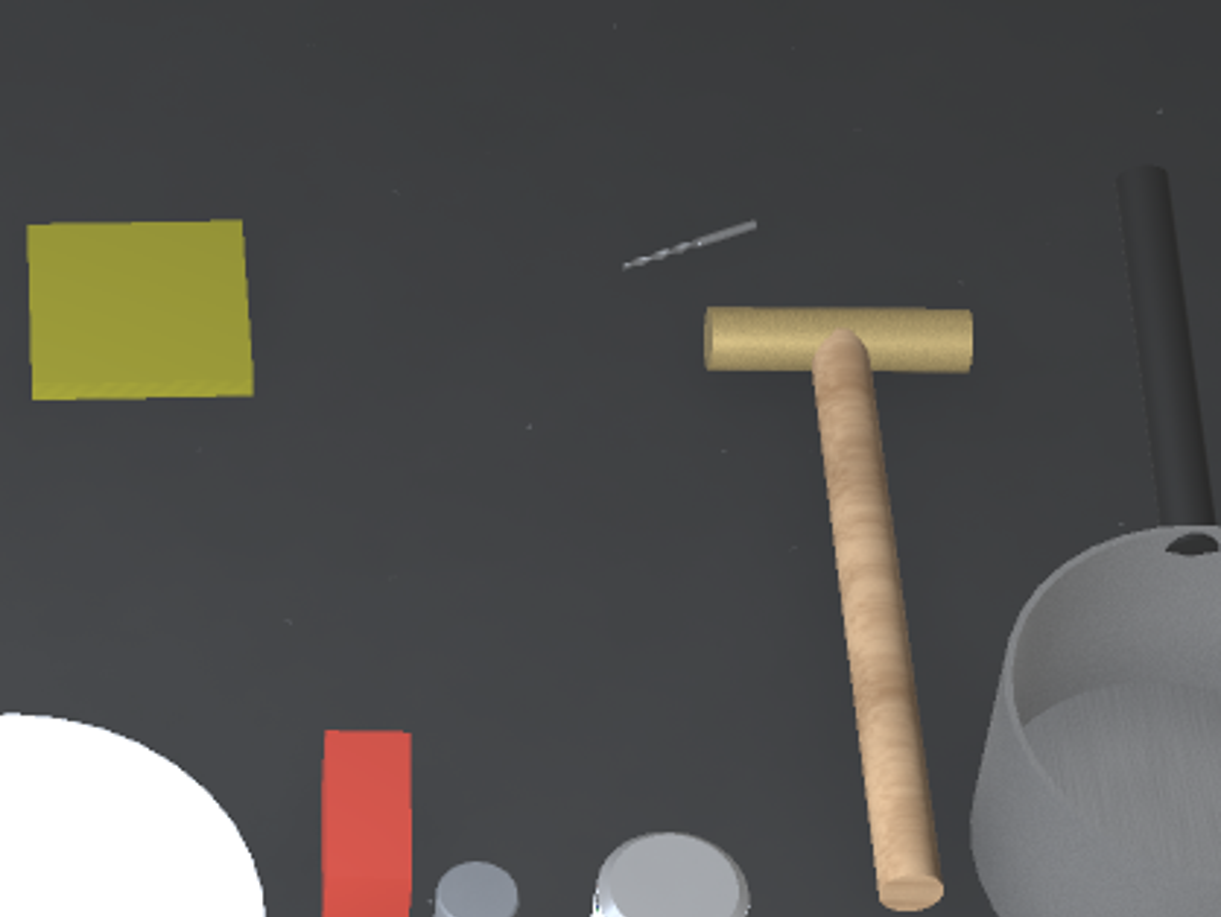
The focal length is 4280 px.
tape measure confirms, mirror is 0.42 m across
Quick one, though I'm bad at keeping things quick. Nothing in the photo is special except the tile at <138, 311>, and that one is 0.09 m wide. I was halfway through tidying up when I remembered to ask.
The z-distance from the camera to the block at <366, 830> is 1.59 m.
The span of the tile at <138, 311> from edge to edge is 0.09 m.
